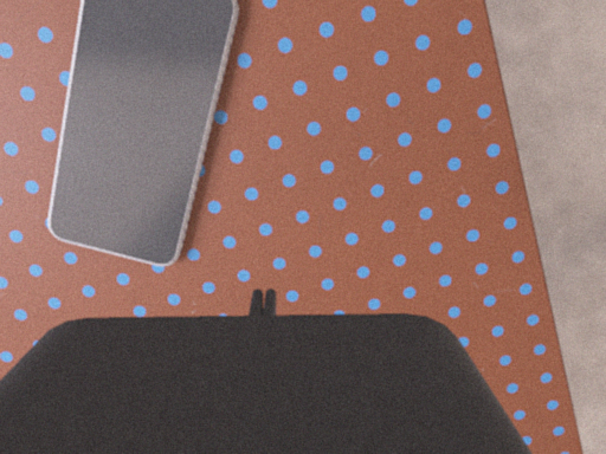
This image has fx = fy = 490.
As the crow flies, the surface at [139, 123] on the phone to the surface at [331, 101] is 10.5 cm.
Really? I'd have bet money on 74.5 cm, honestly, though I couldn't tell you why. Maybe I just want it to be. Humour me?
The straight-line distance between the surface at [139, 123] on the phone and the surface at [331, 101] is 10.5 cm.
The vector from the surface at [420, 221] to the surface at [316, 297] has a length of 7.9 cm.
